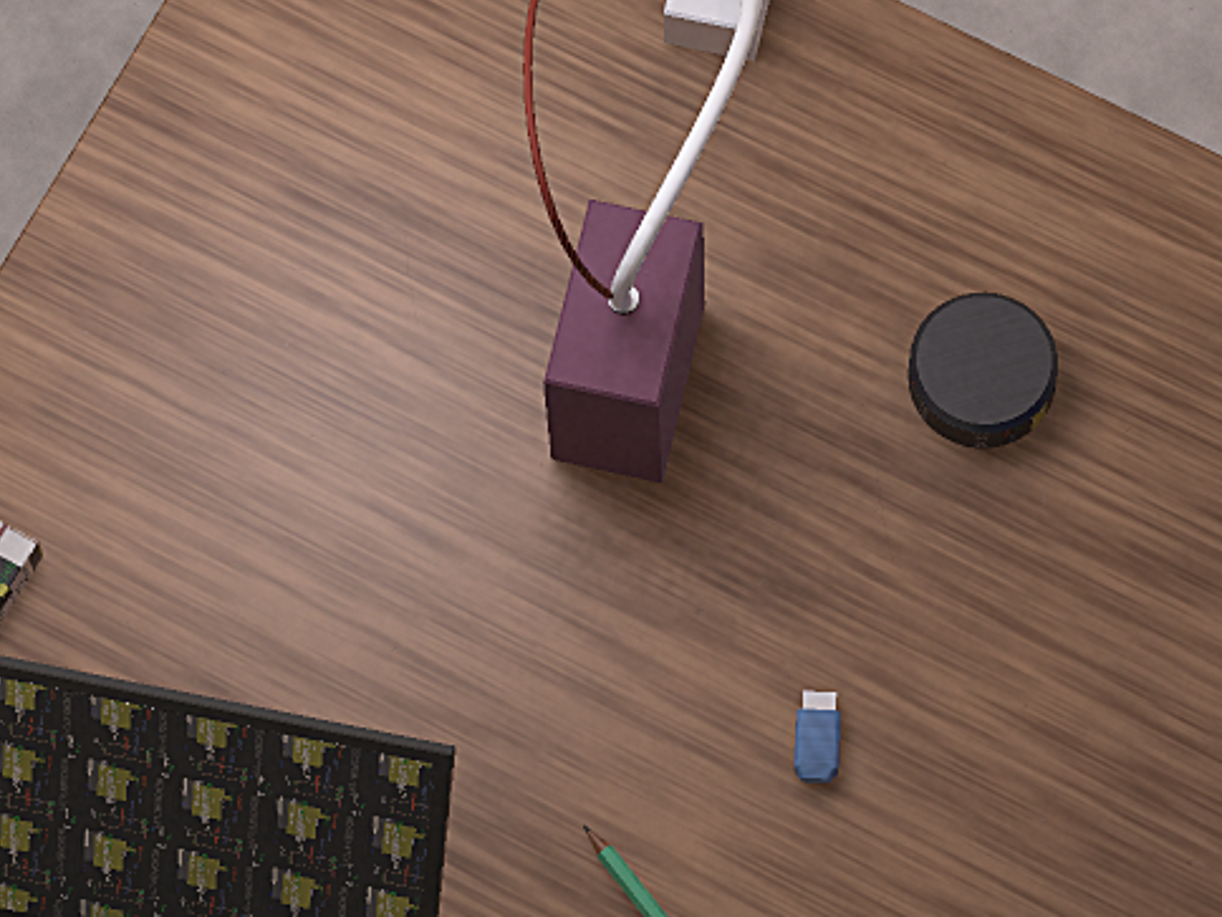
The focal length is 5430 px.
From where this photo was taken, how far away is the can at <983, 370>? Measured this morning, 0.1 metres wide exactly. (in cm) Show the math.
Actual span ≈ 10.0 cm (given)
Endpoints: (910, 370), (1056, 370)
Span in pixels = 1056 - 910 = 146 px
Distance from the camera = focal length * actual span / span in pixels = 5430 * 10.0 / 146 = 371.9 cm
